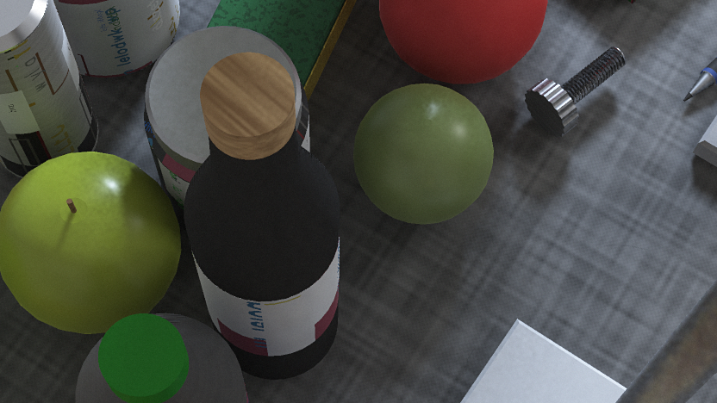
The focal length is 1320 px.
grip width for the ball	6.5 cm.
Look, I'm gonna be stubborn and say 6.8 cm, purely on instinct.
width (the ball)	6.5 cm.
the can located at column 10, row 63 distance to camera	54.6 cm.
